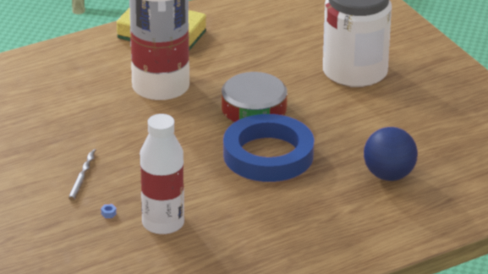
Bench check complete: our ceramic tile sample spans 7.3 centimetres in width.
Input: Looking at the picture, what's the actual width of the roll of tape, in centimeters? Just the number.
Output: 11
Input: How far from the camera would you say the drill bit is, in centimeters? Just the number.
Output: 224
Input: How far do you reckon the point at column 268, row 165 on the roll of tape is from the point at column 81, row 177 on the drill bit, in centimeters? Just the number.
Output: 23
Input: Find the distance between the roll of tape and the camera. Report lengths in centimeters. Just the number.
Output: 224
